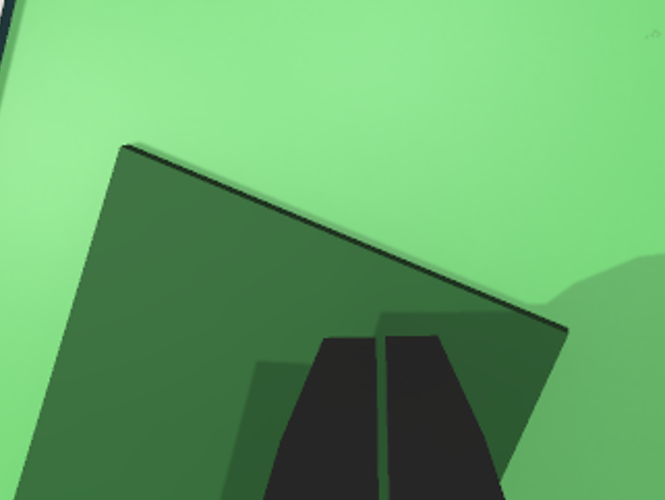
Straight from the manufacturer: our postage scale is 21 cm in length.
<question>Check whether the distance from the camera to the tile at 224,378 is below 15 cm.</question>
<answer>Yep</answer>
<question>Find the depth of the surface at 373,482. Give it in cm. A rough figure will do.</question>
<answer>7 cm</answer>
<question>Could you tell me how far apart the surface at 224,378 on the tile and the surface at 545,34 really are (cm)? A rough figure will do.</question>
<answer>6 cm</answer>
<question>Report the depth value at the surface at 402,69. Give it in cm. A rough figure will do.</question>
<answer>10 cm</answer>
